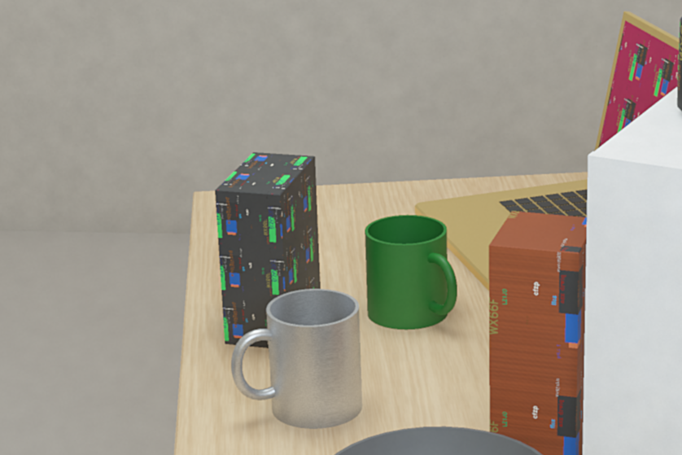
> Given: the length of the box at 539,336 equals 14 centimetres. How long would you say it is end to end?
14 centimetres.
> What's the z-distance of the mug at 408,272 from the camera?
125 centimetres.
